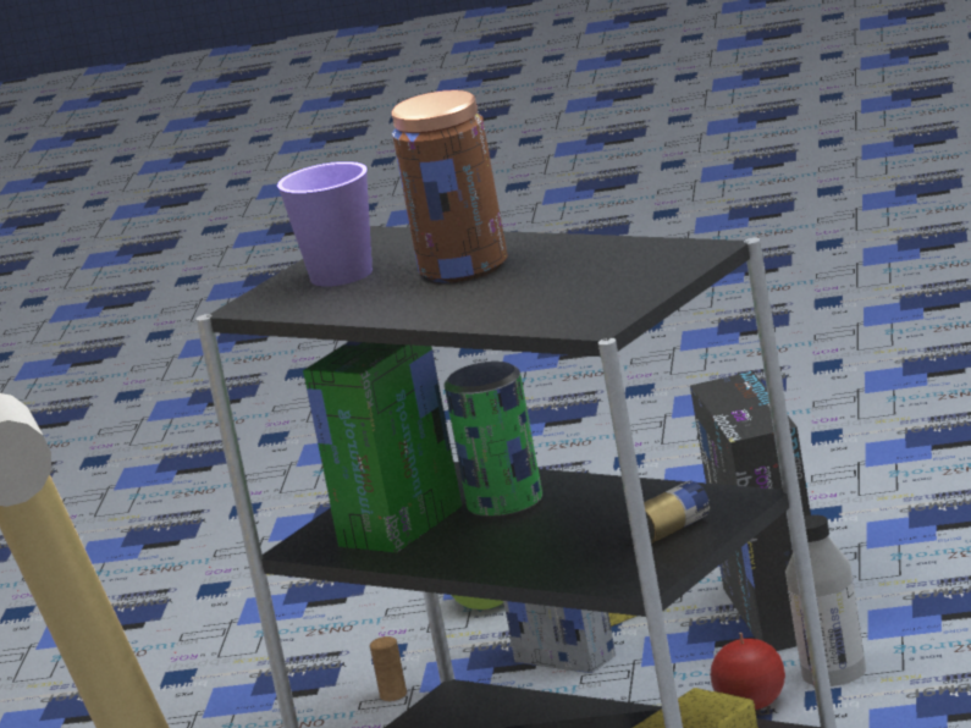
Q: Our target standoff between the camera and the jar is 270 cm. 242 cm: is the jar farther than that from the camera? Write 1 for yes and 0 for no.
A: 1
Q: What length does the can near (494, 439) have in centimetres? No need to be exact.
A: 13 cm
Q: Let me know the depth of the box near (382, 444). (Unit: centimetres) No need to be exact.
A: 304 cm
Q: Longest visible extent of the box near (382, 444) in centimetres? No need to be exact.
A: 18 cm
